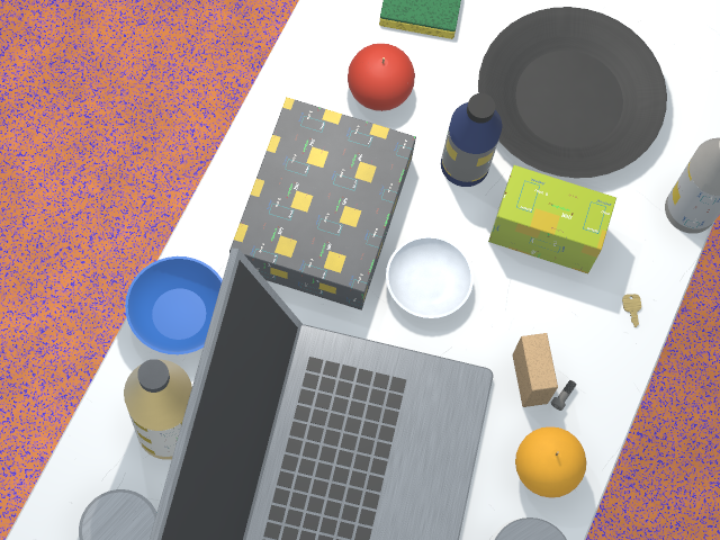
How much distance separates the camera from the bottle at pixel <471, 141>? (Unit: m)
1.69 m.
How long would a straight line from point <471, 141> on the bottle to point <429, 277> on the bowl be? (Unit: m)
0.17 m.
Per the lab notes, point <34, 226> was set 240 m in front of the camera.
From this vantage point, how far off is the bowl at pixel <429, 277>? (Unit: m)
1.75 m.
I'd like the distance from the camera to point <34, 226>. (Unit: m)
Roughly 2.48 m. The 240 m figure must have the wrong number or unit.
